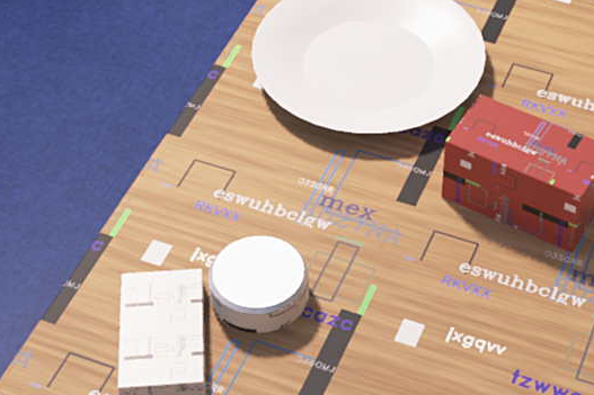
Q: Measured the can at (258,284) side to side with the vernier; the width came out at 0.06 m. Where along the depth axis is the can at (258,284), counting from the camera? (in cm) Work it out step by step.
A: True size ≈ 6.0 cm (as stated)
Endpoints: (209, 284), (308, 284)
Size in pixels = 308 - 209 = 99 px
Focal length ≈ 1470 px
Distance = focal length * true size / size in pixels = 1470 * 6.0 / 99 = 89.1 cm
